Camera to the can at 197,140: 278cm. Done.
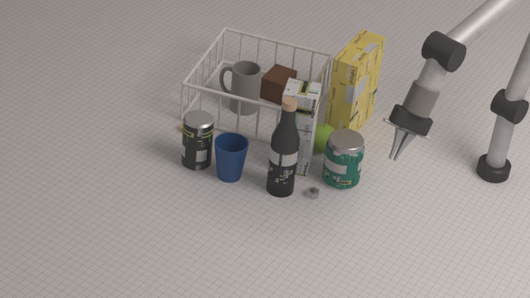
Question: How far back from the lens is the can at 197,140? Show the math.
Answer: Distance from the camera = 278.0 cm, as given
So the depth is 278.0 cm.
